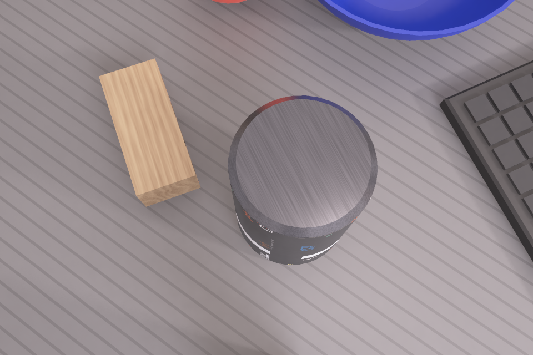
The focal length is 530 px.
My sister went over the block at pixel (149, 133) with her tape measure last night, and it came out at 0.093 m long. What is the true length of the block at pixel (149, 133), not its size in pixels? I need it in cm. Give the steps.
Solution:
Physical span = 9.3 cm (from the question)
There's nothing to calculate: the length is 9.3 cm.
